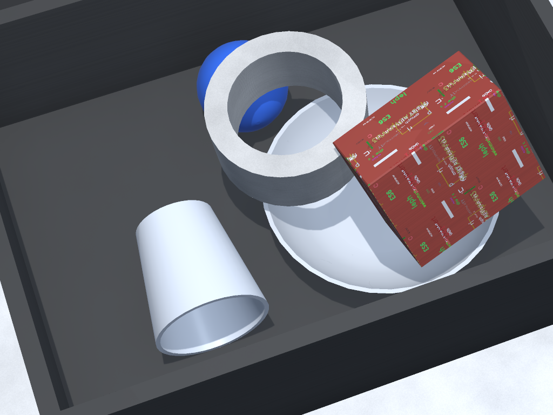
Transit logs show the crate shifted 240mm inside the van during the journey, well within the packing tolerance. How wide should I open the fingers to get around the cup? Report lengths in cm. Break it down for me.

Distance ≈ 84.0 cm
Endpoints: (148, 303), (236, 251)
Apparent size = √((236 − 148)² + (303 − 251)²) = 102 px
Focal length ≈ 1280 px
Real size = distance × apparent size ÷ focal length = 84.0 × 102 ÷ 1280 = 6.7 cm
